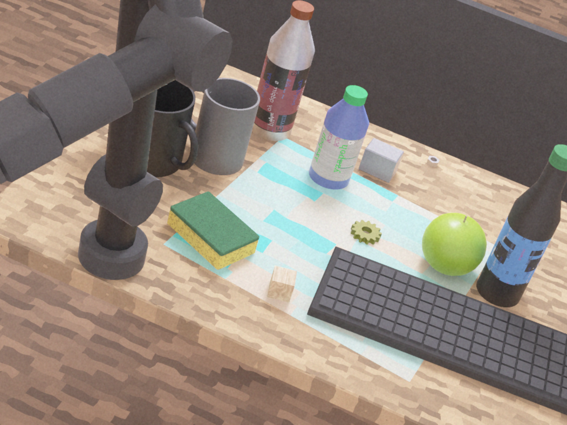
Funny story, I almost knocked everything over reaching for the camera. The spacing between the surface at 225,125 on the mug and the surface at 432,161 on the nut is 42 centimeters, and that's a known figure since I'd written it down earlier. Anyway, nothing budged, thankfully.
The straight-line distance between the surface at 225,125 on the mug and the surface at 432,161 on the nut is 42 centimeters.
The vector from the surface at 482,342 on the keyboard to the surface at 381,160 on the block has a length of 40 centimeters.
